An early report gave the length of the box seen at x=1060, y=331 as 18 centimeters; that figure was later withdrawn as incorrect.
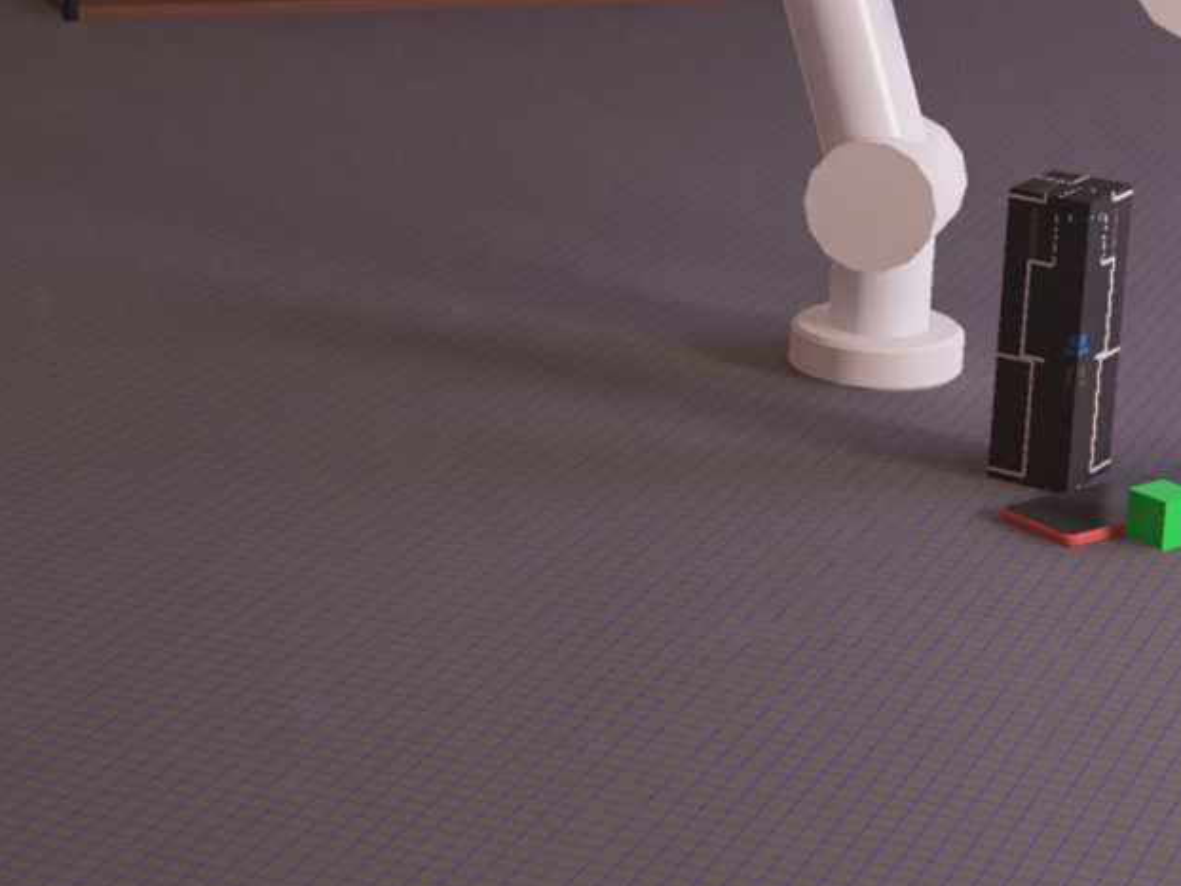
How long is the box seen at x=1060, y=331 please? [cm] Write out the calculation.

Depth ≈ 244.8 cm
Edges: (1045, 489), (1072, 174)
Apparent span = √((1072 - 1045)² + (489 - 174)²) = 316 px
Focal length ≈ 3550 px
Physical span = depth · apparent span / focal length = 244.8 · 316 / 3550 = 21.8 cm
